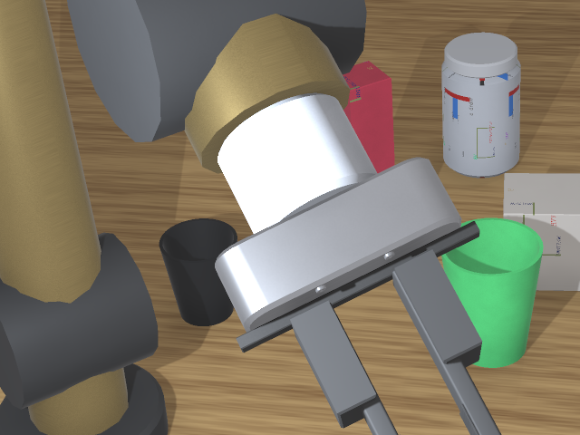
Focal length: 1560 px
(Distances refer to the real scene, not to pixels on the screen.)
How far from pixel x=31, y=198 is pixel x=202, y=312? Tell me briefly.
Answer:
29.3 cm
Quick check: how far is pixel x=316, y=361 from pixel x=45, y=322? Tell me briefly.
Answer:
~48.7 cm
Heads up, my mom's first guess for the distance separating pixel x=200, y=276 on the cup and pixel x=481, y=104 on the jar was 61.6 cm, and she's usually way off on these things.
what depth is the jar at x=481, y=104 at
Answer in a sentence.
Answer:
That's 148.5 cm.
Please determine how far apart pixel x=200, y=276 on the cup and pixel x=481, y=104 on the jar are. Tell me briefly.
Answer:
Just about 34.1 cm.
